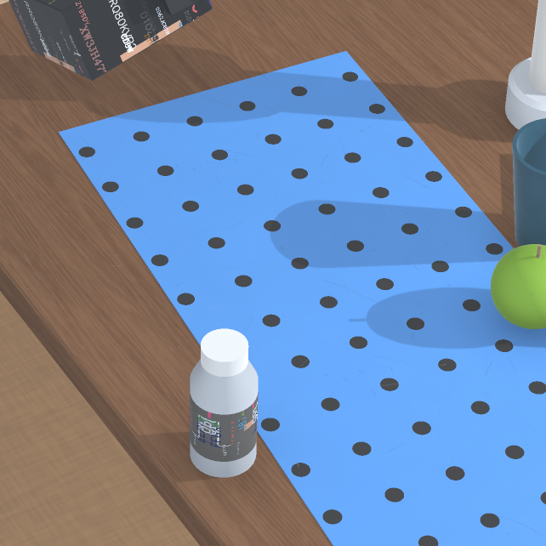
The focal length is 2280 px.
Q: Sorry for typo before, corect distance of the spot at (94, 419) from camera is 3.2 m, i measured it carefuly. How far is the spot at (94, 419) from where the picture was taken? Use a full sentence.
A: The z-distance from the camera to the spot at (94, 419) is 3.2 m.
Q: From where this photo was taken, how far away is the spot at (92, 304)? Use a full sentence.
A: Along the camera's viewing axis, the spot at (92, 304) is 1.94 m out.
